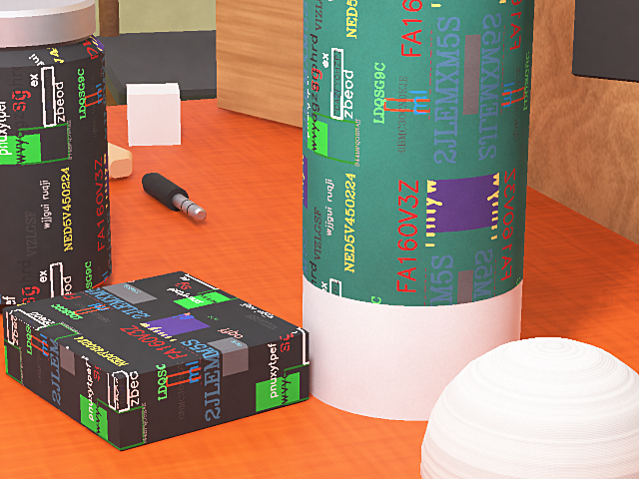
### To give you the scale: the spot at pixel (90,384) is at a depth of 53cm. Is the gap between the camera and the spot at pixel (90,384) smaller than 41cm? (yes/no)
No.

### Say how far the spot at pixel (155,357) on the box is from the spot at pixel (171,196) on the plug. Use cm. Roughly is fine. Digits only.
26

